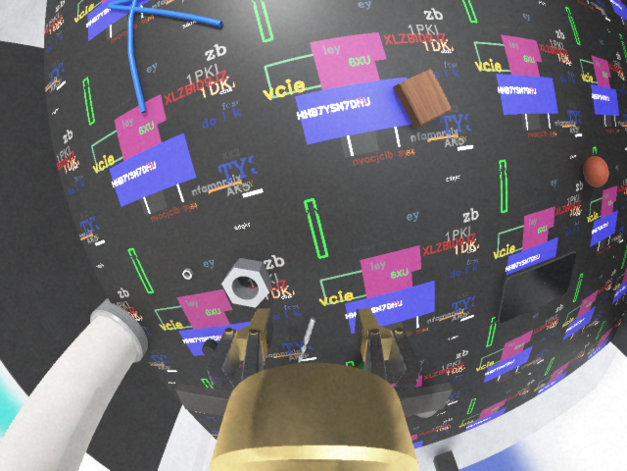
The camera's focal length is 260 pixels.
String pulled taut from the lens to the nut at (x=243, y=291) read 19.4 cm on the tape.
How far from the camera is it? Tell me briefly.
The depth is 19.4 cm.

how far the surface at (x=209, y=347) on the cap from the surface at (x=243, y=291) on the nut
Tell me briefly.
Straight line: 7.2 cm.

